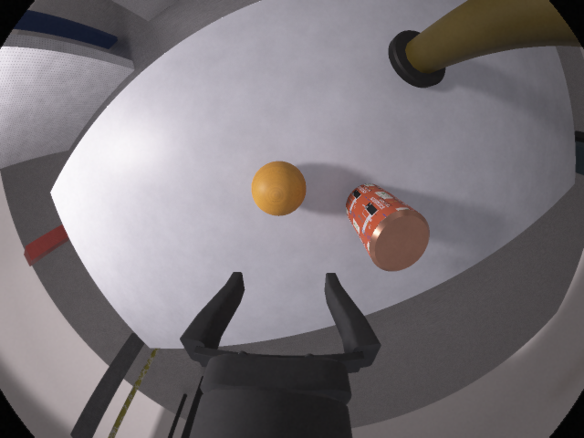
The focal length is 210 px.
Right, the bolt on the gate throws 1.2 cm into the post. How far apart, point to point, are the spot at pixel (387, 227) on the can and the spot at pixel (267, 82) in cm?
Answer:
22.9 cm
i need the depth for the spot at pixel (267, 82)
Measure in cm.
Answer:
23.5 cm
